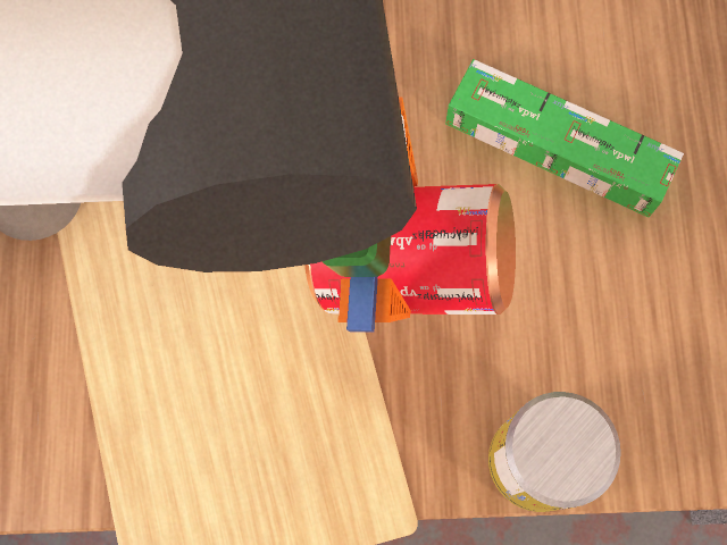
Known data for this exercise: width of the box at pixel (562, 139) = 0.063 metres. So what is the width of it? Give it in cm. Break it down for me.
Actual size = 6.3 cm (from the question)
There's nothing to calculate: the width is 6.3 cm.
